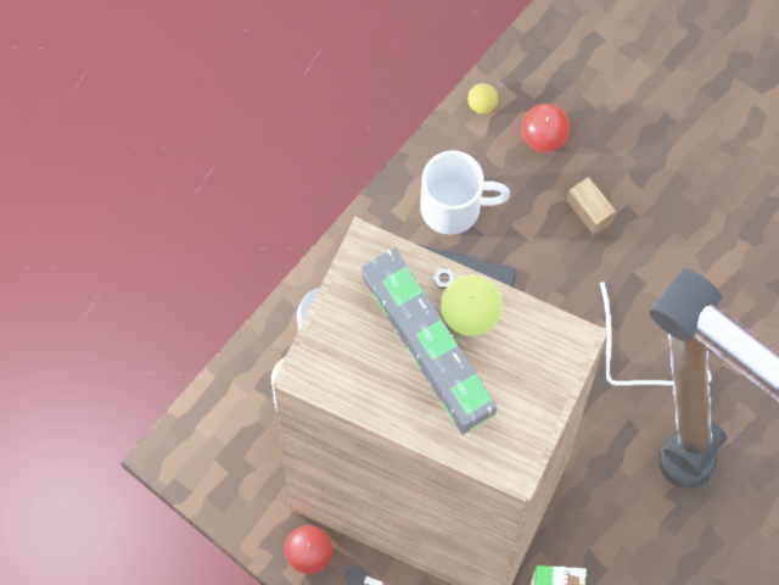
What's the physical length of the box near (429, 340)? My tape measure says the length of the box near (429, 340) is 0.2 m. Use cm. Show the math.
True size = 20.0 cm, as given
There's nothing to calculate: the length is 20.0 cm.
